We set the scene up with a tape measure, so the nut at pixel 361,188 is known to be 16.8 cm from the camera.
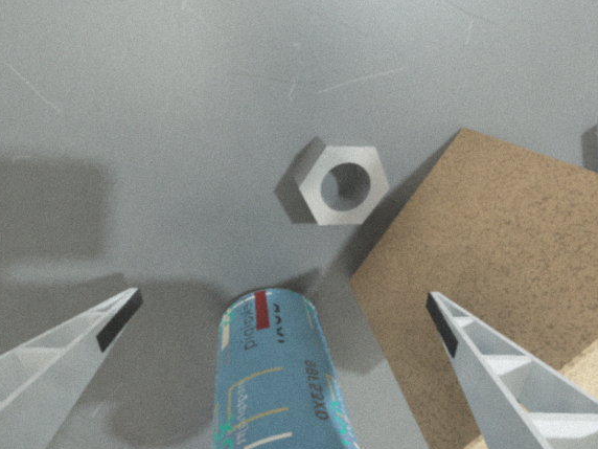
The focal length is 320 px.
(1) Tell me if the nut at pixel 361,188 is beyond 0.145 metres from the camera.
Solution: yep
